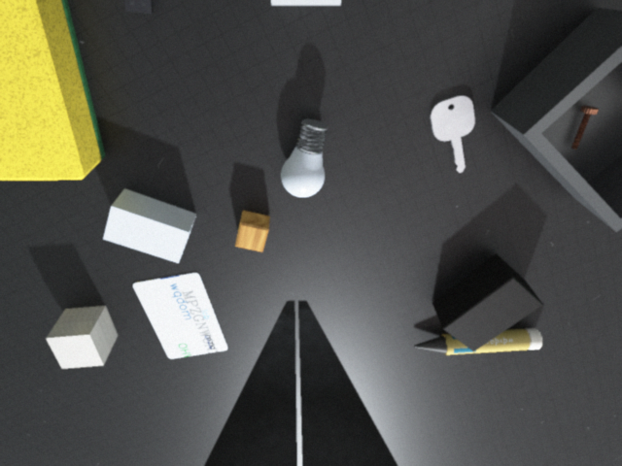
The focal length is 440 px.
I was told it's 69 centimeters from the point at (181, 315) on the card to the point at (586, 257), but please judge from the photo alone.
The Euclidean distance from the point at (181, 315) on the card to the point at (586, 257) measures 33 centimeters.
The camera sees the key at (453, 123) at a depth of 28.3 centimeters.
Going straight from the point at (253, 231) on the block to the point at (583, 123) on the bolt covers 22.6 centimeters.
